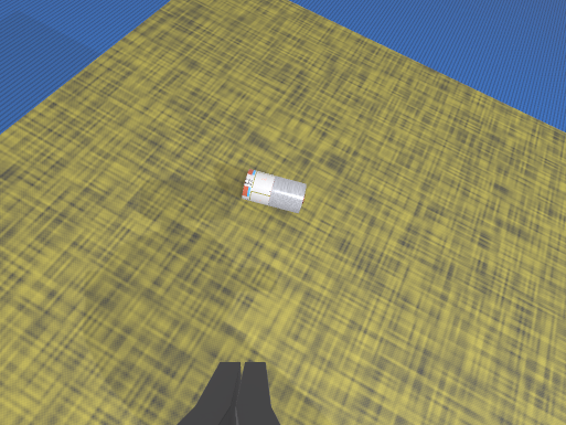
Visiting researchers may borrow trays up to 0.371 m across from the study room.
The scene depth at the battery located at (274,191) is 0.295 m.
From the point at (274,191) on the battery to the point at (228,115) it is 0.11 m.
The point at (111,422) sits 0.221 m from the camera.
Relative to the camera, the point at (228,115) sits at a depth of 0.358 m.
